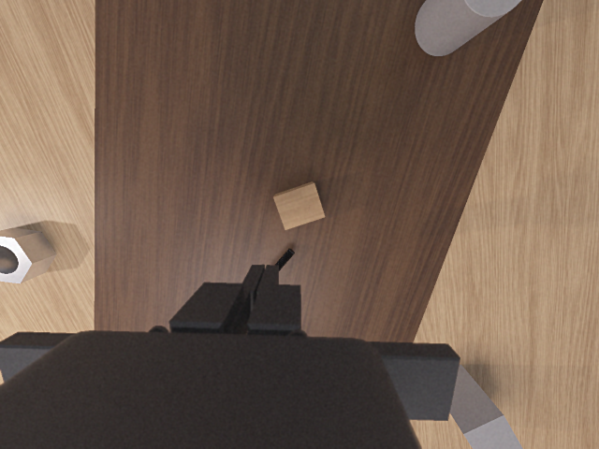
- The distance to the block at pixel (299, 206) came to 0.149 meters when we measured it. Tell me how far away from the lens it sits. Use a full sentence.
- The z-distance from the camera to the block at pixel (299, 206) is 0.149 meters.
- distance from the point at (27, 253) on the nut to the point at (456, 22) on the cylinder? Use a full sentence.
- The straight-line distance between the point at (27, 253) on the nut and the point at (456, 22) on the cylinder is 0.283 meters.
